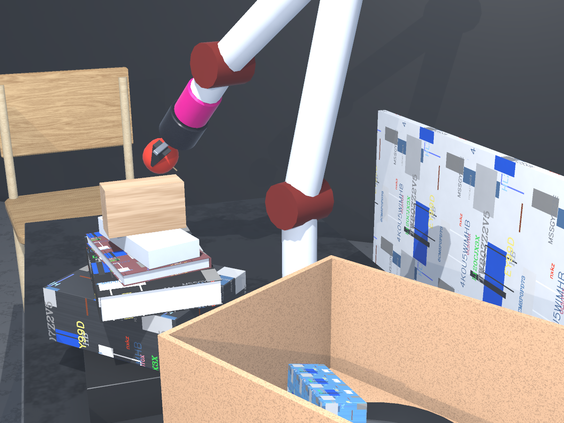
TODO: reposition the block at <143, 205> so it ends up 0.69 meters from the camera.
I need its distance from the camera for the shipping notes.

0.936 meters.

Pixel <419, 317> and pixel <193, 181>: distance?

2.589 meters.

